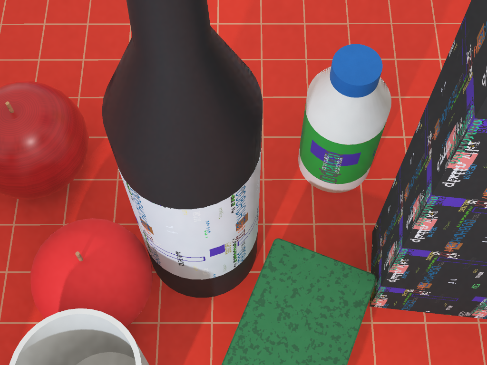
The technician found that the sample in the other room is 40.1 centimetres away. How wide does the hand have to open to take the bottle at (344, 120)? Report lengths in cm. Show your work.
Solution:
Distance from the camera ≈ 45.5 cm
Endpoints: (305, 105), (382, 130)
Size in the image = √((382 - 305)² + (130 - 105)²) = 81 px
Focal length ≈ 710 px
Actual size = distance from the camera · size in the image / focal length = 45.5 · 81 / 710 = 5.2 cm
